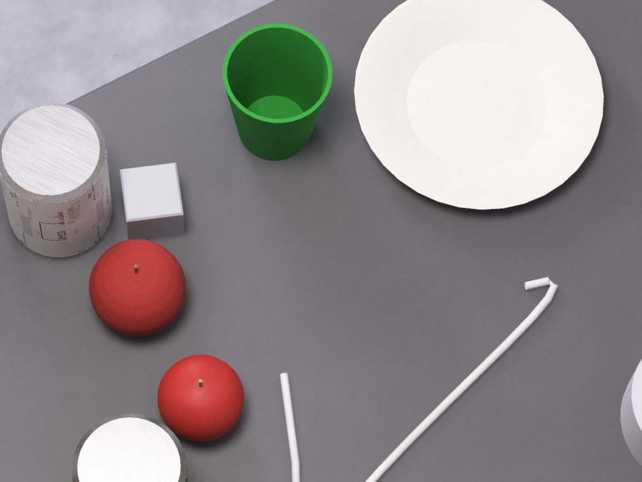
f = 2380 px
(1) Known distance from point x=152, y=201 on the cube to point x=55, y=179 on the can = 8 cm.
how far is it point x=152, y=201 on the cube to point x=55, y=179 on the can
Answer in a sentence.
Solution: The straight-line distance between point x=152, y=201 on the cube and point x=55, y=179 on the can is 8 cm.
